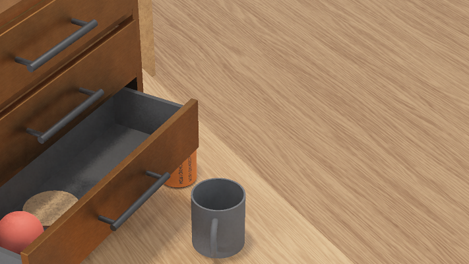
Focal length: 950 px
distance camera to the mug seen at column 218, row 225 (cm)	149
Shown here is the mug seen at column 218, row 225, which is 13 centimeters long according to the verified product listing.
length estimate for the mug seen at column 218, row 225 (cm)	13
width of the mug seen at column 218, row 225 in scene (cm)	8
